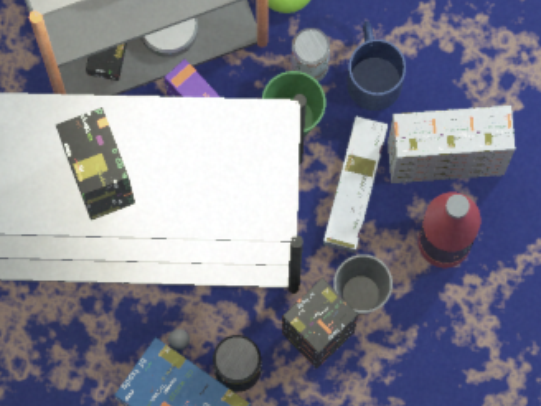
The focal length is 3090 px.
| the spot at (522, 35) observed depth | 14.5 feet |
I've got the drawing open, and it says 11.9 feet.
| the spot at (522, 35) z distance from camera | 11.9 feet |
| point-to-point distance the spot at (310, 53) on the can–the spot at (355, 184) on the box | 0.5 feet |
